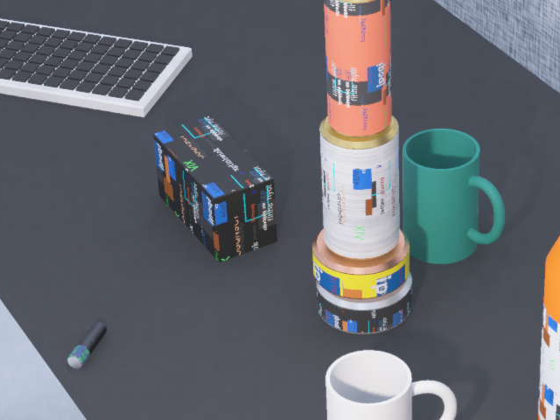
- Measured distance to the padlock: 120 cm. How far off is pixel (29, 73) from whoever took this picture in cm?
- Close to 197 cm.
